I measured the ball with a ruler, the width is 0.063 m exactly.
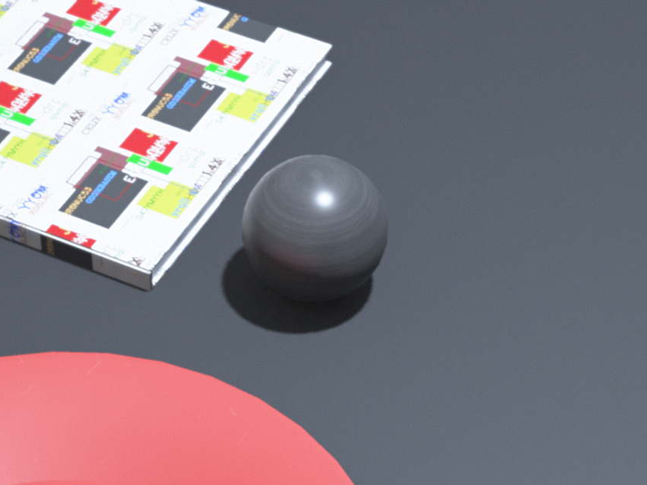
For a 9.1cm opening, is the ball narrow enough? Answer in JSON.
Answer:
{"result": true}
